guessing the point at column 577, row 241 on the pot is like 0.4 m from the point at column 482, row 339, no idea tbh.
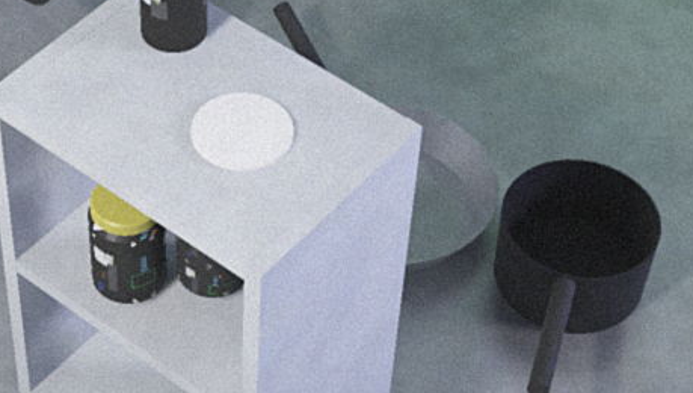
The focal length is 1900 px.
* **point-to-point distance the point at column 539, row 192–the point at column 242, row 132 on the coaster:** 0.59 m
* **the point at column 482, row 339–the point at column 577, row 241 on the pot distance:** 0.18 m
